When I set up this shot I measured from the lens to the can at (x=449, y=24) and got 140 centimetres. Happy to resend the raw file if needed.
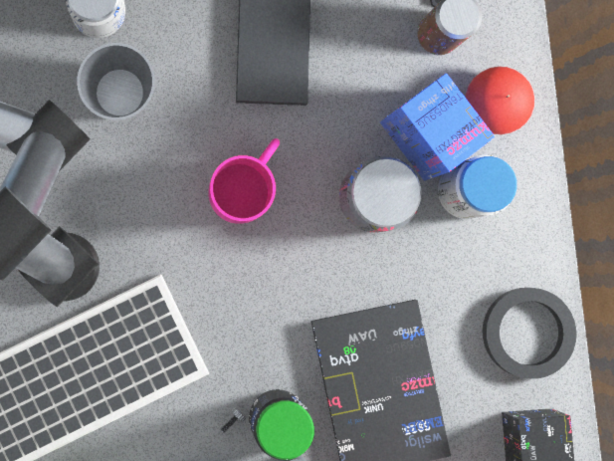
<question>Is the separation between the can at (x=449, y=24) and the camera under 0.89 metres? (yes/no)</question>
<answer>No</answer>
